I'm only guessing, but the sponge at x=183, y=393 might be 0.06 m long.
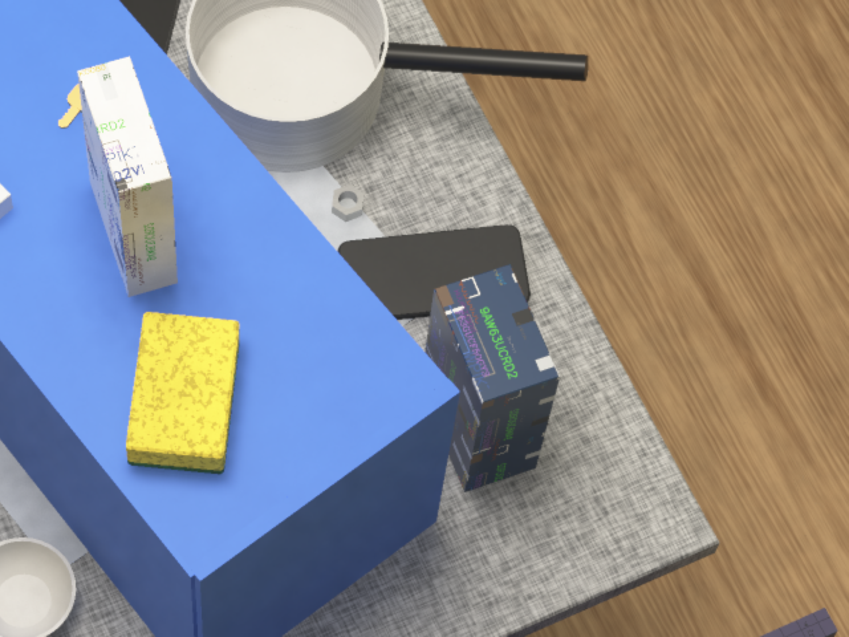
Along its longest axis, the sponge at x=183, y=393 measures 0.11 m.
